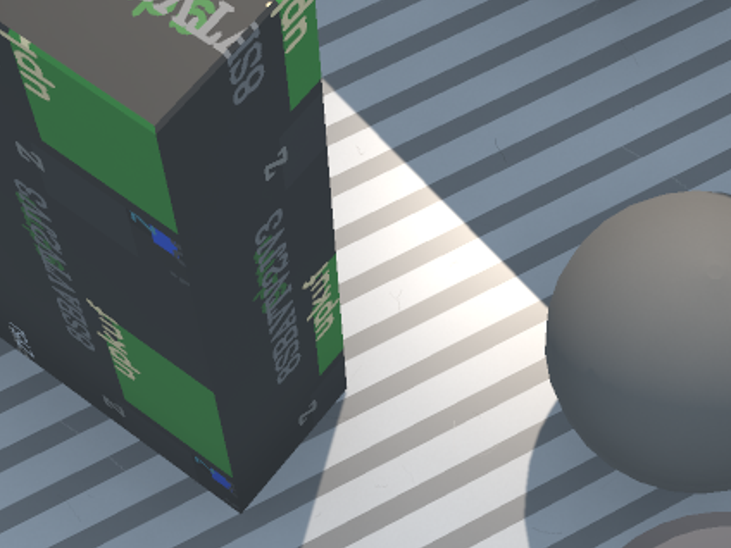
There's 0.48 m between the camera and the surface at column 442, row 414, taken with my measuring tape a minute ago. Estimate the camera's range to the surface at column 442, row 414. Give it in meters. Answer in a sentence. It's 0.48 m away.
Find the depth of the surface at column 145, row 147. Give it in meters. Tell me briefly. Depth: 0.327 m.
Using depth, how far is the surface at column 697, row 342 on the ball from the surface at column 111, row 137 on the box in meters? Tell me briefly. Straight line: 0.142 m.
